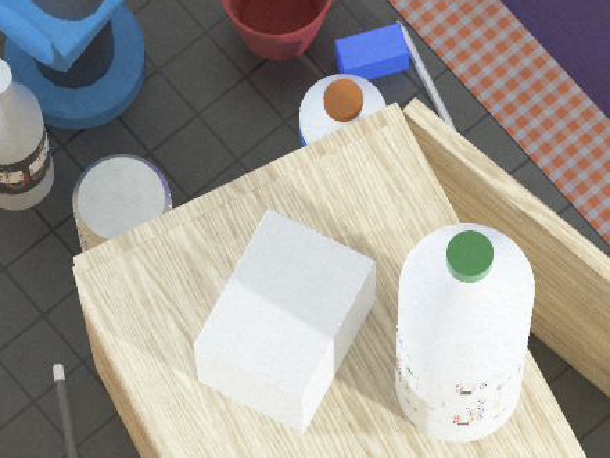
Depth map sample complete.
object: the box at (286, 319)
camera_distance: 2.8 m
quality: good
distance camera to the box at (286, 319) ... 2.8 m
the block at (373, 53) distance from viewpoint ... 3.2 m
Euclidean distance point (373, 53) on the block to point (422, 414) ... 0.5 m
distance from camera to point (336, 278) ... 2.8 m
